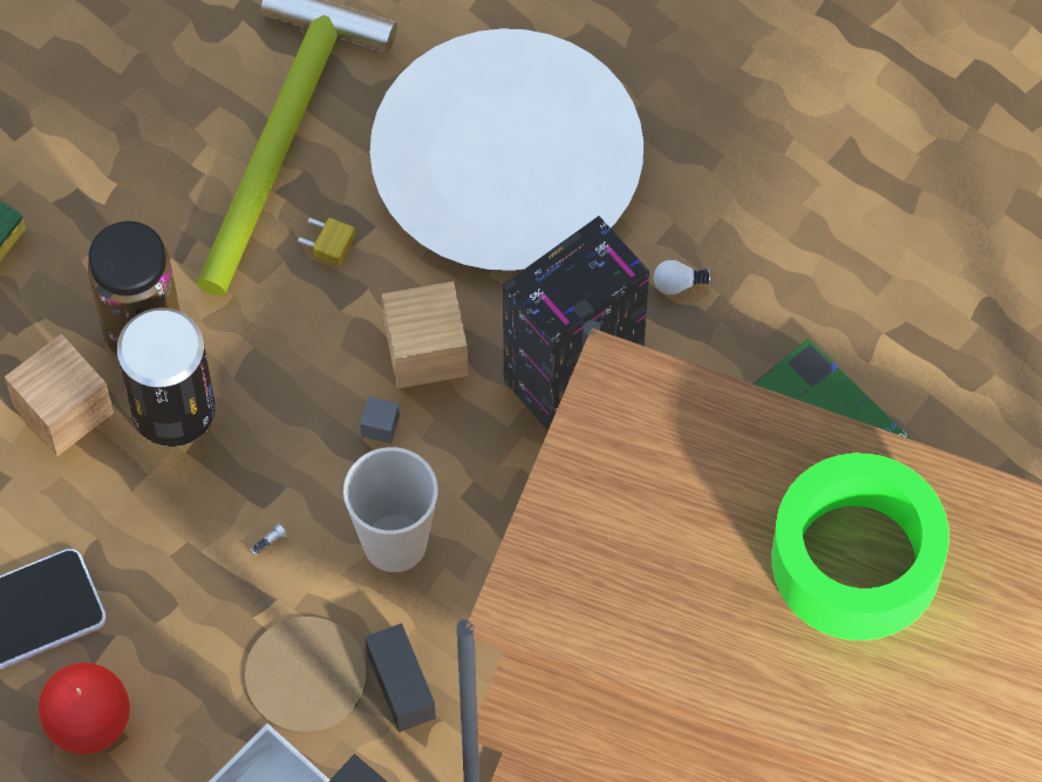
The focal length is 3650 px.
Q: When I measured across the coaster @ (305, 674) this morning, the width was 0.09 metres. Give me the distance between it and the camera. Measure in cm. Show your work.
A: Physical span = 9.0 cm, as given
Opposite edges: (245, 674), (366, 674)
Apparent span = 366 - 245 = 121 px
Depth = focal length × physical span / apparent span = 3650 × 9.0 / 121 = 271.5 cm
